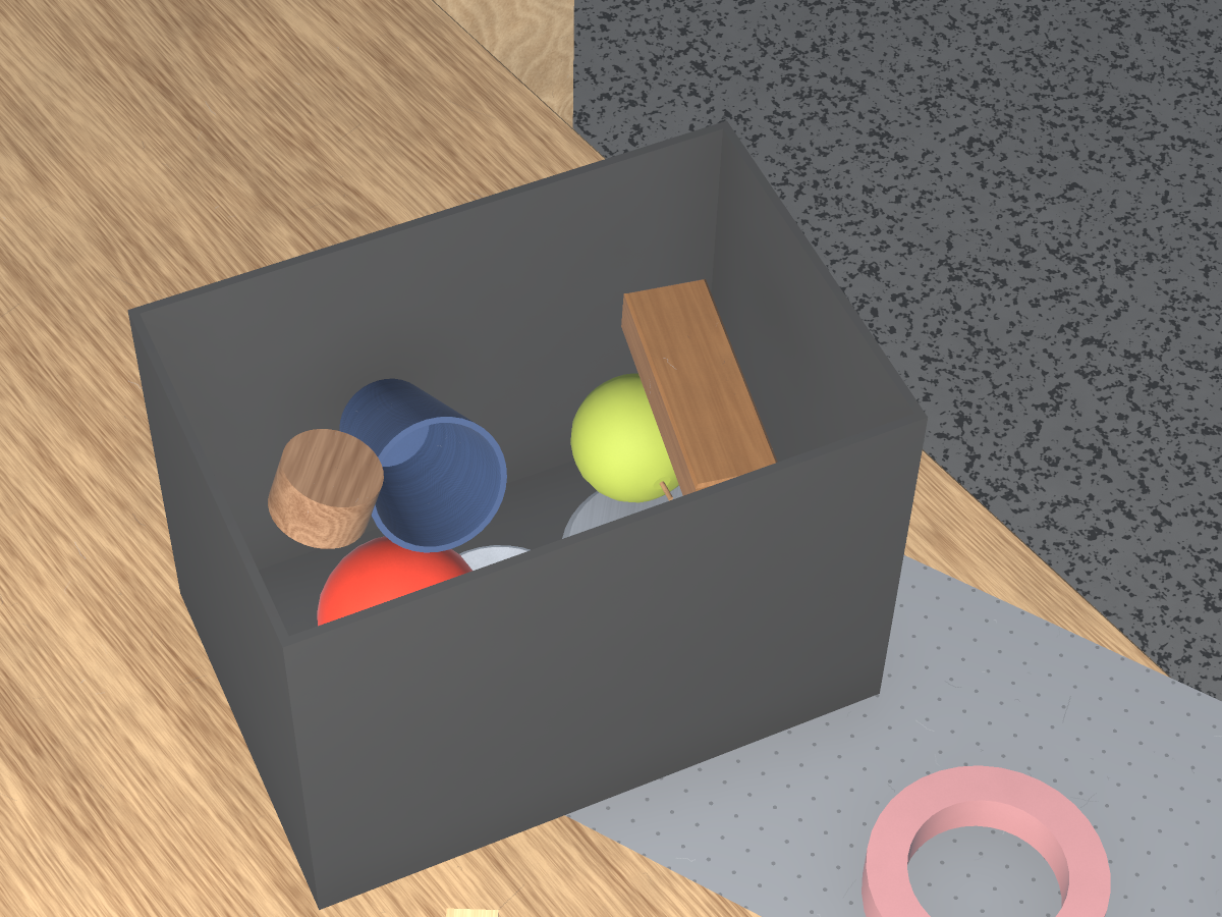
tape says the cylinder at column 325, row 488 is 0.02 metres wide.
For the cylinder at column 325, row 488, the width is 0.02 metres.
